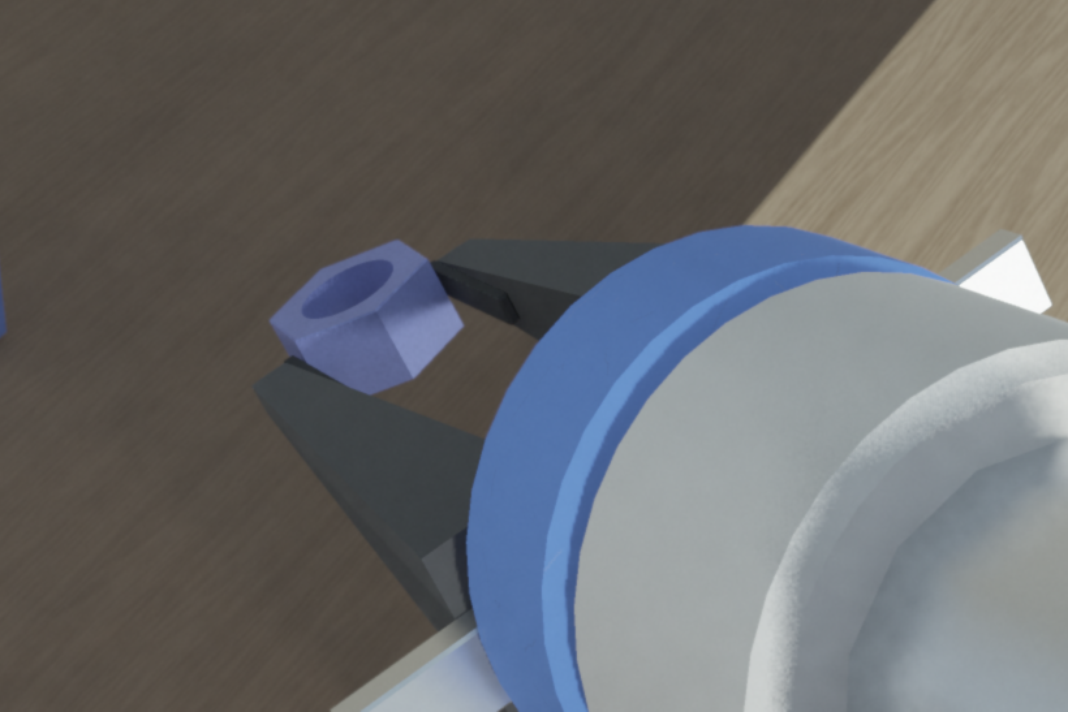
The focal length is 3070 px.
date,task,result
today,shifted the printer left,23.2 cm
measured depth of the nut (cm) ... 49.4
